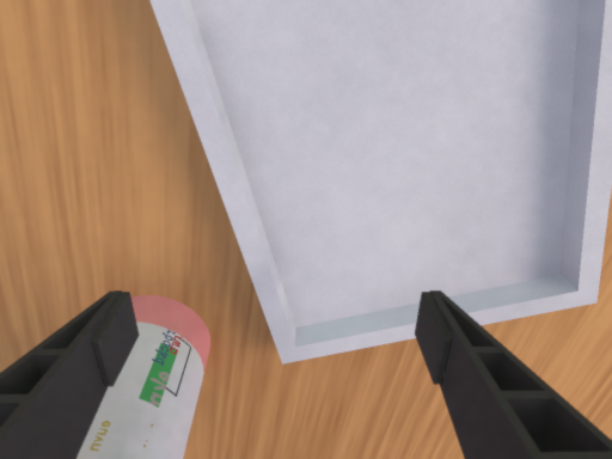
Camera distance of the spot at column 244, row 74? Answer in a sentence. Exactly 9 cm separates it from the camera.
The distance between the lens and the spot at column 244, row 74 is 9 cm.
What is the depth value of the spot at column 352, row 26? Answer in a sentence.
Measured from the camera, the spot at column 352, row 26 is 9 cm away.
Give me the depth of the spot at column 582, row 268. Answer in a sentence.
Along the camera's viewing axis, the spot at column 582, row 268 is 11 cm out.
